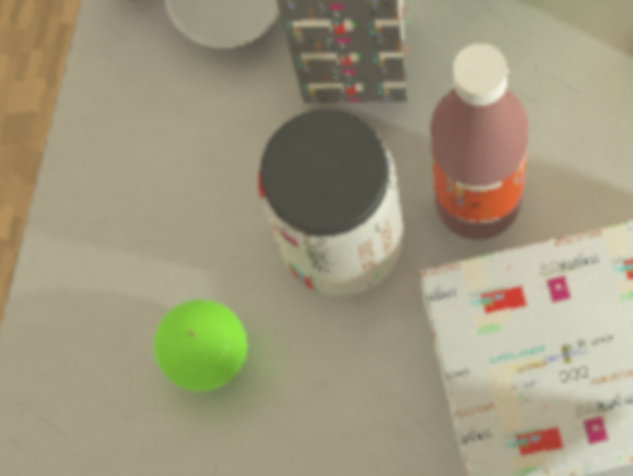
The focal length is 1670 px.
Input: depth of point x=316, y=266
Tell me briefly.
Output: Close to 42.1 inches.
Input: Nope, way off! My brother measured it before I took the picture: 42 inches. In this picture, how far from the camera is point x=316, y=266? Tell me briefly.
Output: I'll go with the given 42 inches.
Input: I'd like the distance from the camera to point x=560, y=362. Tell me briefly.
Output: 41 inches from the camera.
